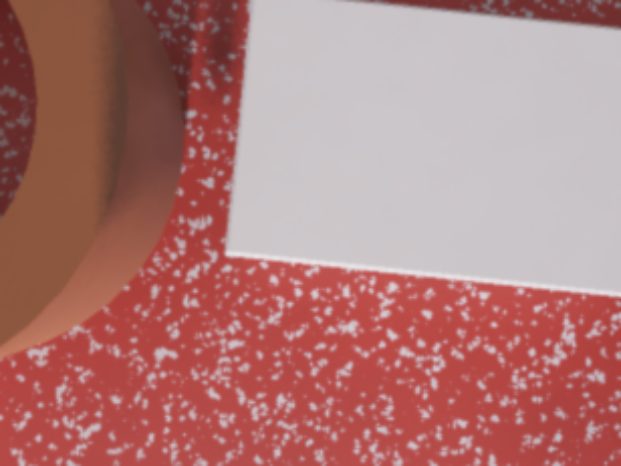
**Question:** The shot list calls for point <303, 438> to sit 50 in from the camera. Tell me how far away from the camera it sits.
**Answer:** 7.3 in

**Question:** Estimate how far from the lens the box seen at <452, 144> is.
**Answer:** 6.3 in

